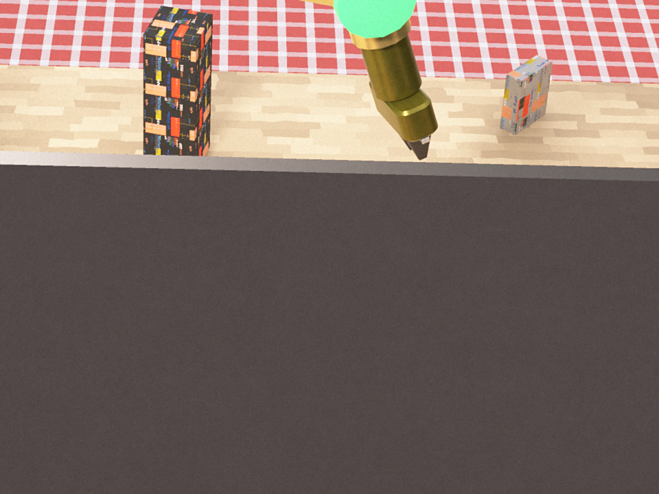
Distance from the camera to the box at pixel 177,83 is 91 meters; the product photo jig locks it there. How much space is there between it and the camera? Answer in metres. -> 91 meters can't be right. It looks like about 2.54 meters.
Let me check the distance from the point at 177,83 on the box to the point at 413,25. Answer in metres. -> 1.68 meters
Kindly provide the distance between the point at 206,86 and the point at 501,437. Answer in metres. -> 0.84 meters
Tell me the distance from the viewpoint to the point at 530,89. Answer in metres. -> 2.72 meters
